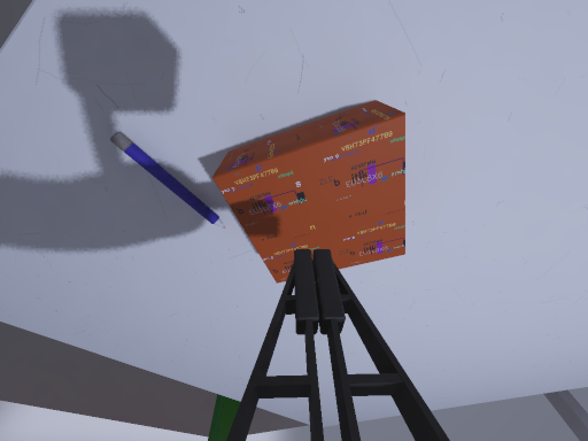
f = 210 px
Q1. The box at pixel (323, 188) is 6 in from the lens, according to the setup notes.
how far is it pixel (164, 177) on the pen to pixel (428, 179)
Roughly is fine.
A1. Approximately 10 in

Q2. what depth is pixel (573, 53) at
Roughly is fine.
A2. Approximately 6 in

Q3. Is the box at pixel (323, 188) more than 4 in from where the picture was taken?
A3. Yes

